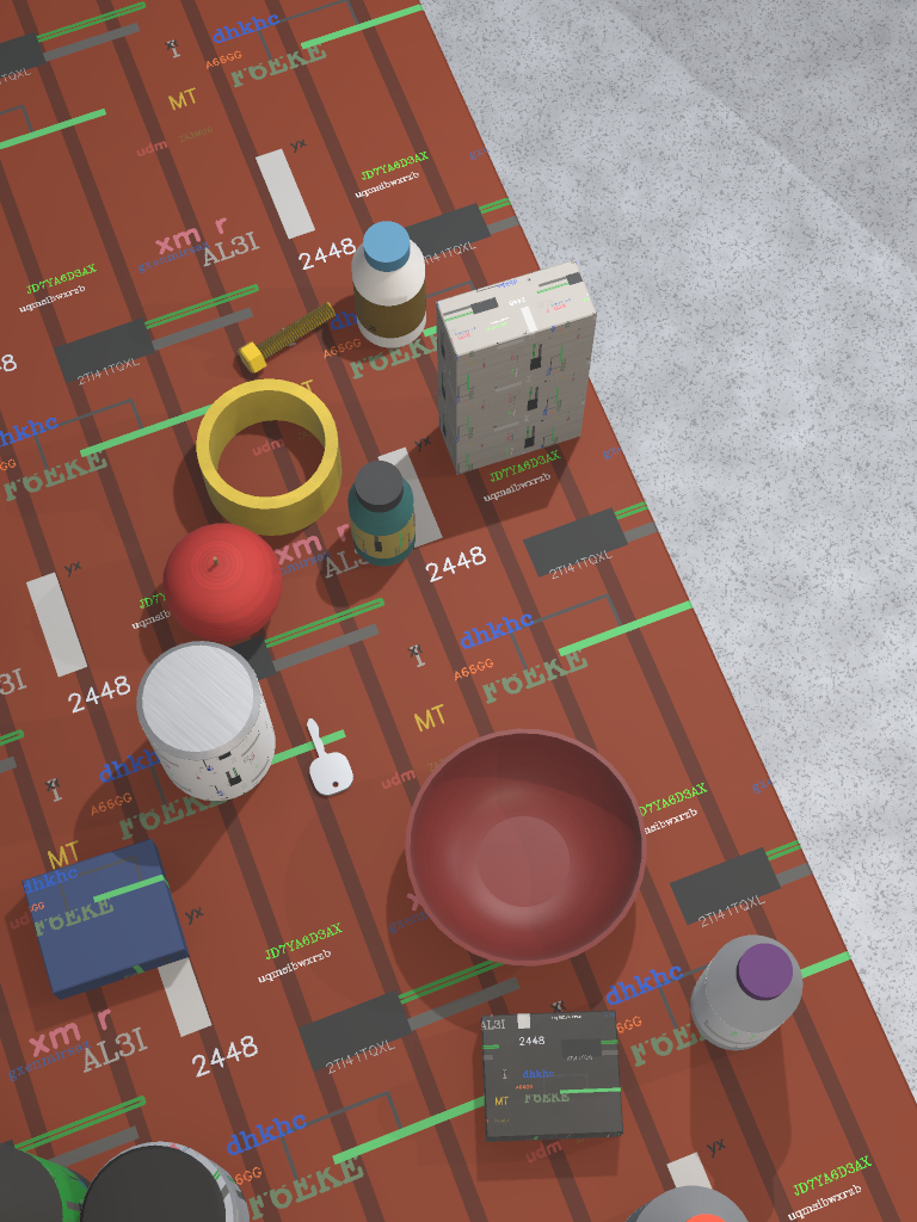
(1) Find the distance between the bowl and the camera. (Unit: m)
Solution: 1.3 m.
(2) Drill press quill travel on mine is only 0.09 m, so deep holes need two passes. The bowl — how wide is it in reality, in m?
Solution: 0.15 m.
